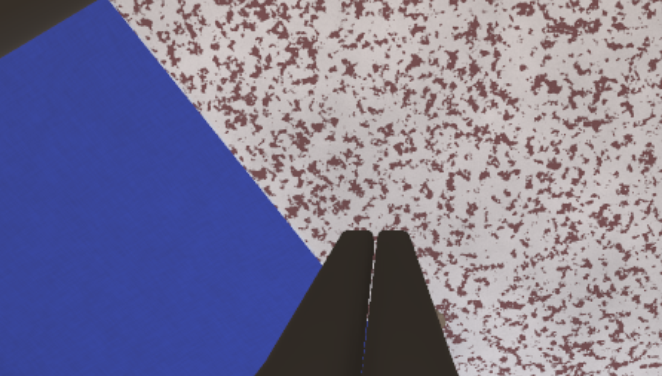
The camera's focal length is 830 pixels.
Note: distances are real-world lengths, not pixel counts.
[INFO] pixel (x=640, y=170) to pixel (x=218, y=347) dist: 122 cm
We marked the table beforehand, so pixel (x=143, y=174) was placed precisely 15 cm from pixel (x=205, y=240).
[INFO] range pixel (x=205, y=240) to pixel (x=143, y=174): 15 cm
